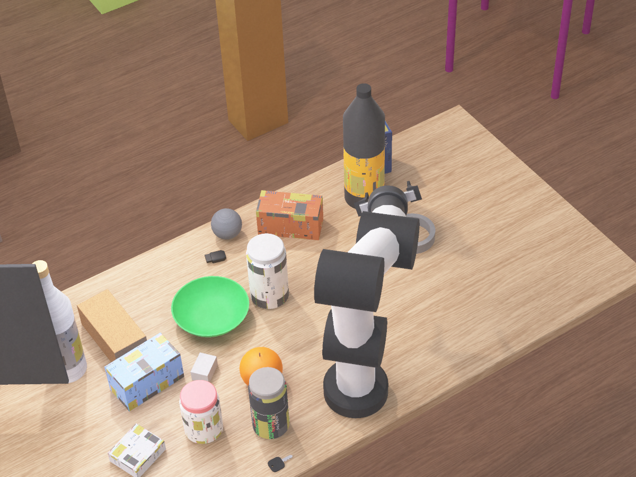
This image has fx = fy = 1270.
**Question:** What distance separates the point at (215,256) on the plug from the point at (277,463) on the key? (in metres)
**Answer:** About 0.53m.

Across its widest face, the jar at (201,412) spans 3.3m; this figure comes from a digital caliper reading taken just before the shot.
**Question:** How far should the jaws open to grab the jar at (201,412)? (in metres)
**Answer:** I think there's been a mix-up: it looks like 0.07m, not 3.3m.

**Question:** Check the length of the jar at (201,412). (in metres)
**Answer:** About 0.12m.

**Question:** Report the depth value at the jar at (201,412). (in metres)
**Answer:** About 2.31m.

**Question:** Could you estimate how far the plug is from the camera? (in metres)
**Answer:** About 2.69m.

